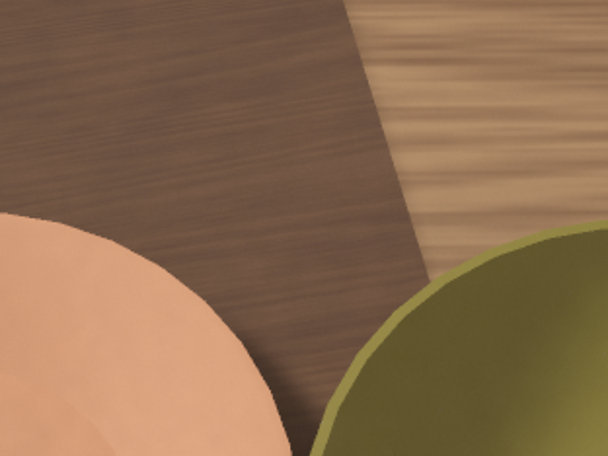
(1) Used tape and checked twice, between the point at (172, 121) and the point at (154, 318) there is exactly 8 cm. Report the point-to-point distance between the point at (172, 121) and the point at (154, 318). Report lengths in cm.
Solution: 8 centimetres
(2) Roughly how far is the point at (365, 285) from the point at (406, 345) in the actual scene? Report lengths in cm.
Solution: 5.4 centimetres
